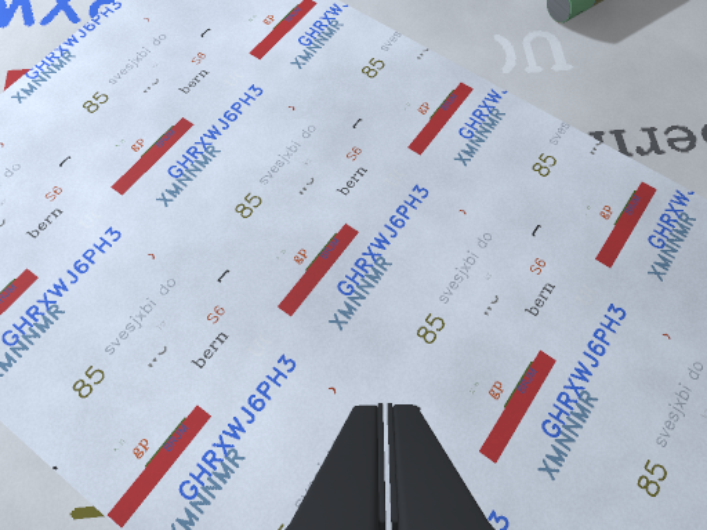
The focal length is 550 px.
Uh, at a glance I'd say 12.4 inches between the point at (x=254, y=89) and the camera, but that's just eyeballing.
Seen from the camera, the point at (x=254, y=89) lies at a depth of 8.9 inches.
